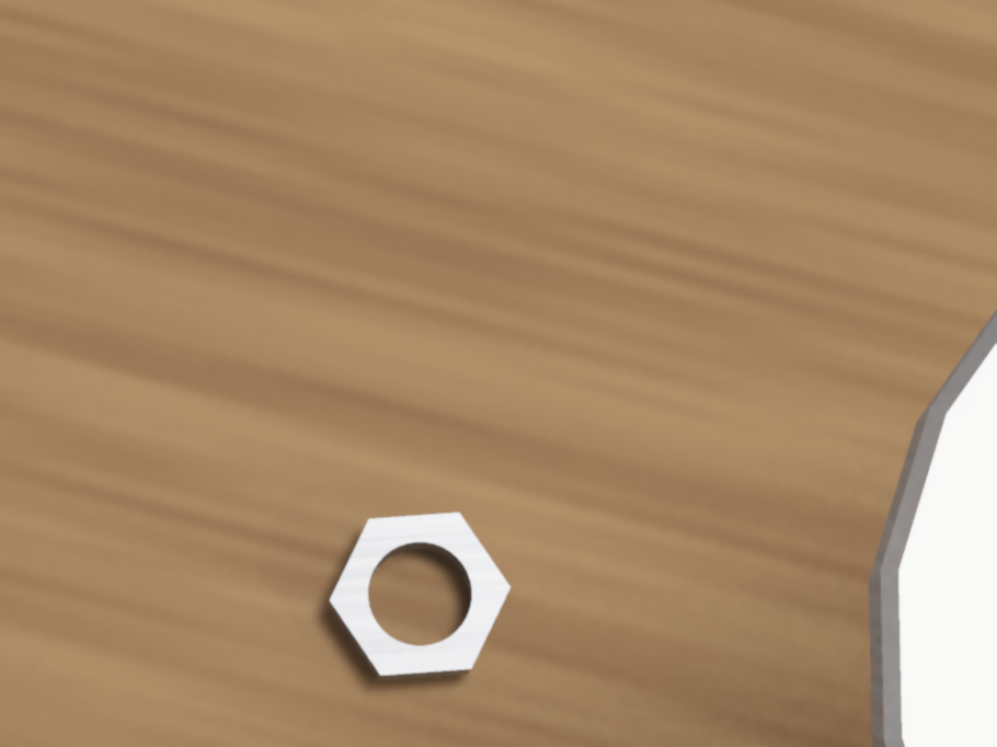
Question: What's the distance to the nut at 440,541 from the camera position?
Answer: about 587 mm

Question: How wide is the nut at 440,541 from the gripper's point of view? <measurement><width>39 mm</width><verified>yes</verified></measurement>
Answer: 39 mm

